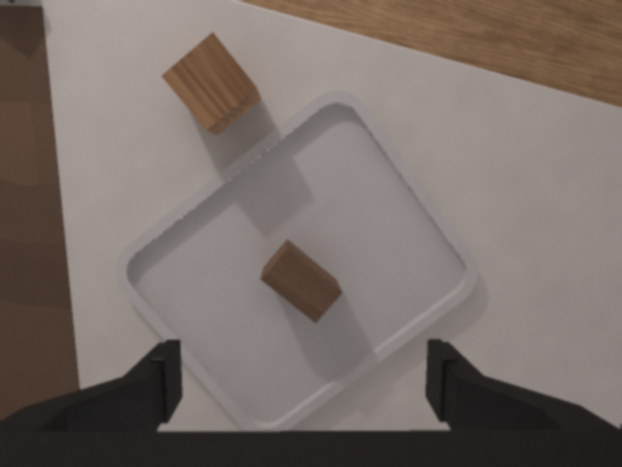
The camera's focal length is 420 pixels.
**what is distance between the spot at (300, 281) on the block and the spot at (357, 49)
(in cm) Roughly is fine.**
Approximately 17 centimetres

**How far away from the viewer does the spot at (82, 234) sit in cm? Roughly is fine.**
Approximately 30 centimetres

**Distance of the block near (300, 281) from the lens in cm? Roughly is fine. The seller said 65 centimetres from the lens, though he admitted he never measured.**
Approximately 27 centimetres

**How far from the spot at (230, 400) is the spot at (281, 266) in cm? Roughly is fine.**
Approximately 12 centimetres

